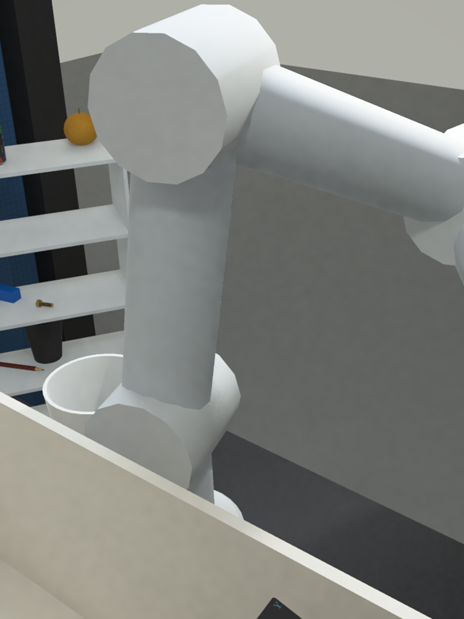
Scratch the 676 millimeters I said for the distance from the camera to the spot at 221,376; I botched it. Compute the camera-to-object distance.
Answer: Approximately 617 millimeters
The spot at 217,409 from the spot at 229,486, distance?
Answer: Approximately 173 millimeters
